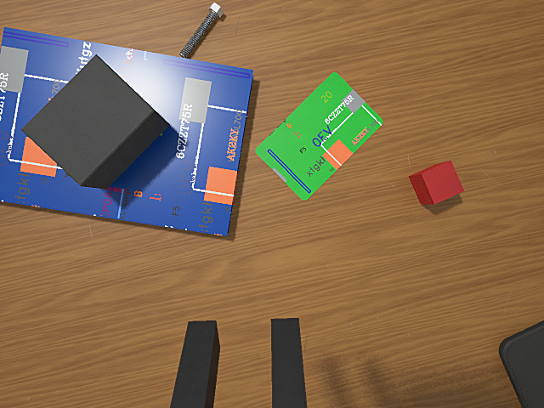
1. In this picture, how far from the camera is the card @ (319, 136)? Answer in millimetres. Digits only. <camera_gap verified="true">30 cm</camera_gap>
300
